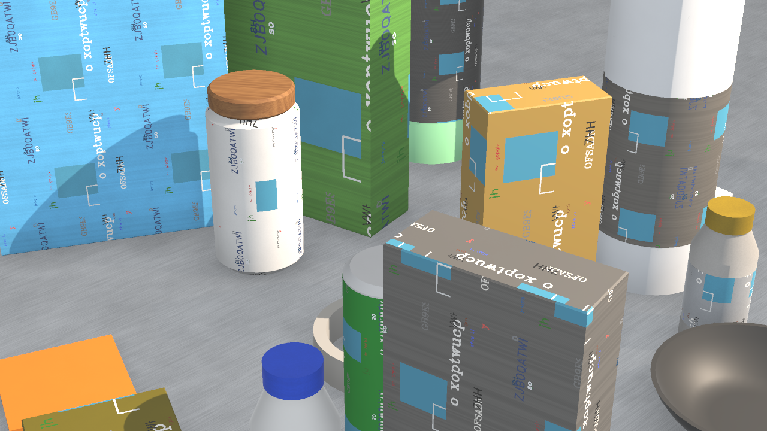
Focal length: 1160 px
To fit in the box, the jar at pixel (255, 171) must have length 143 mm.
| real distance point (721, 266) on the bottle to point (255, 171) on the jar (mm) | 324 |
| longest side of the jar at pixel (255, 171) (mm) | 152 |
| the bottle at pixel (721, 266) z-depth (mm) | 750 |
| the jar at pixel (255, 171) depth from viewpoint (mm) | 823 |
